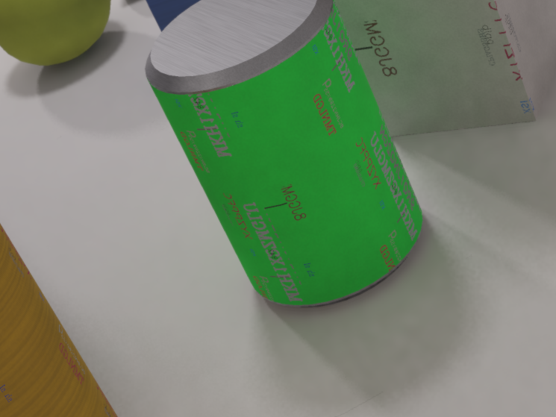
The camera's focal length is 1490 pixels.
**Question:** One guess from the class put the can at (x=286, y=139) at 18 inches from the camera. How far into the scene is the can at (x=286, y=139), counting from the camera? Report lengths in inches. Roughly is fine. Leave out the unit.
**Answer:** 21

